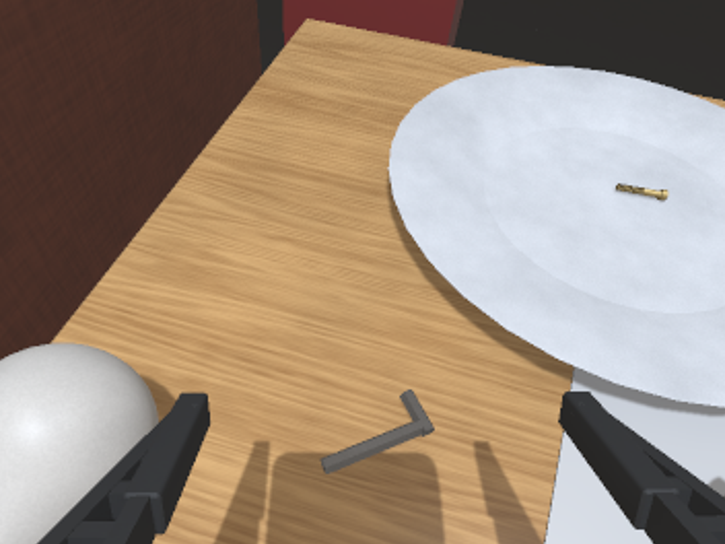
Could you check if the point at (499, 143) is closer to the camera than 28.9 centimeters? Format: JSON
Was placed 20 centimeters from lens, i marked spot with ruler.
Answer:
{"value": true}
